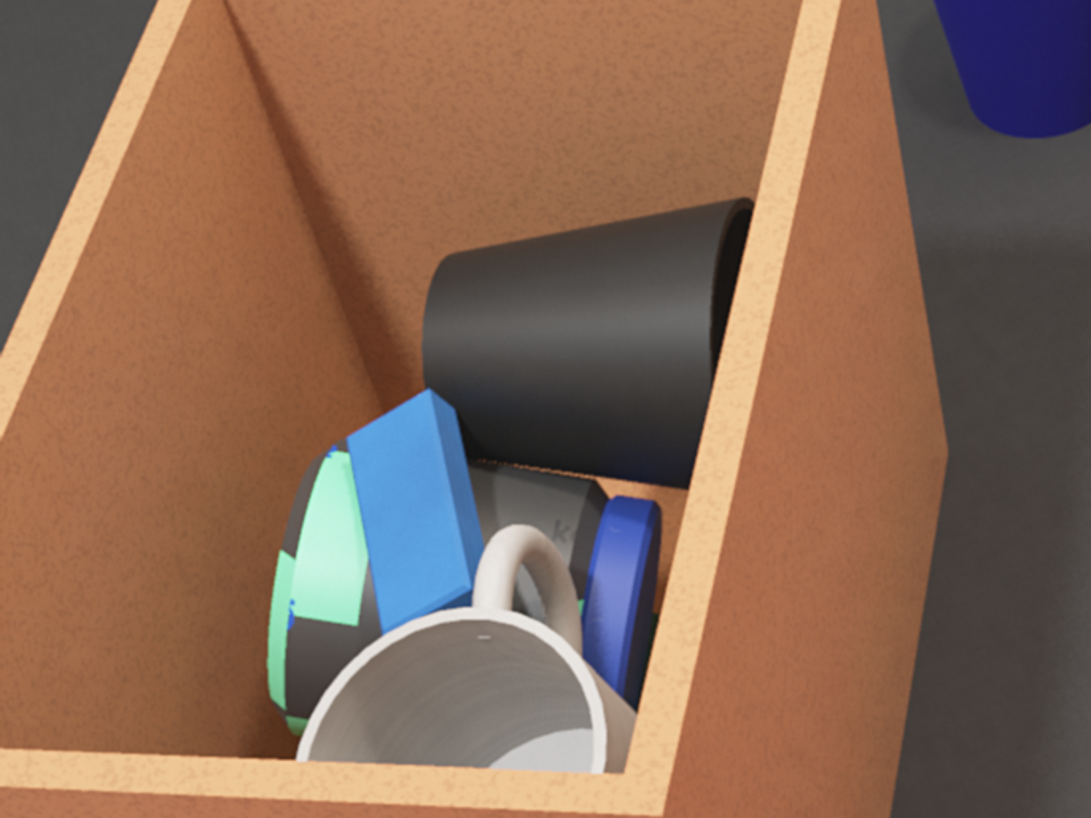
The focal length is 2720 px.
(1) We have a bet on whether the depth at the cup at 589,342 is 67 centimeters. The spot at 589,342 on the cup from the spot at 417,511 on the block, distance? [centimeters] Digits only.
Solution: 6.5
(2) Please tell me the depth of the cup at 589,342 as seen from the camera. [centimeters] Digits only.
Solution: 73.7
